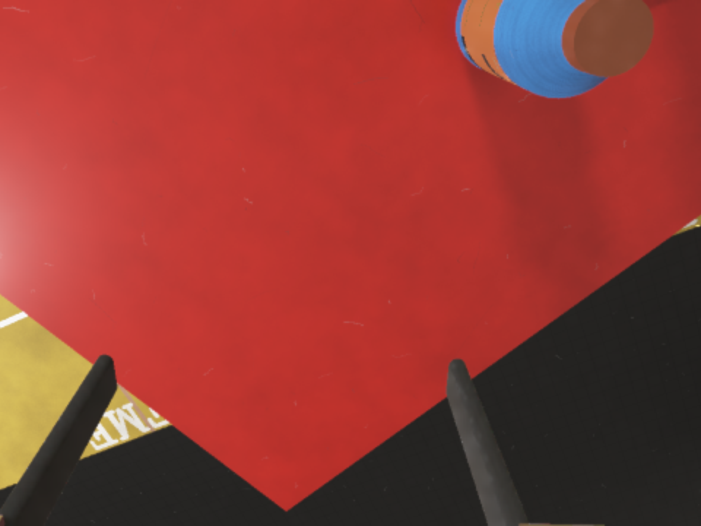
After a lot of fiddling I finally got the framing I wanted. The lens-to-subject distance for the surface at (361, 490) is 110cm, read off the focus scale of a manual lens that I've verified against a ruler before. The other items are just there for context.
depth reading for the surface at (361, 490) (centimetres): 110
